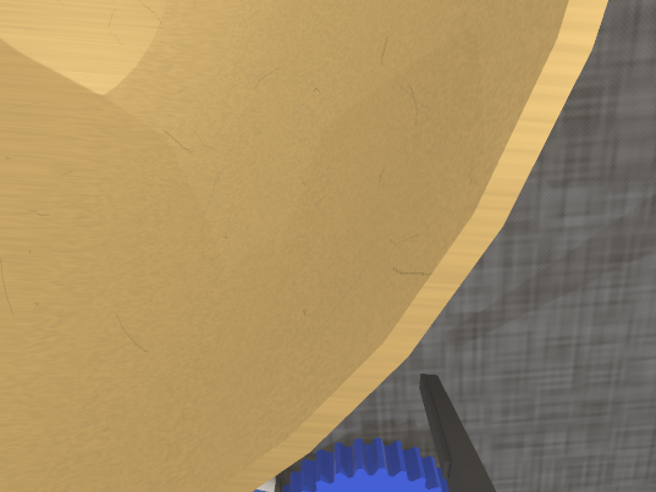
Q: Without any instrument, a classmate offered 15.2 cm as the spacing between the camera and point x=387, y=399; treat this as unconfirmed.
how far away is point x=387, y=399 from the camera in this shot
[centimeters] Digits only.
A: 13.9
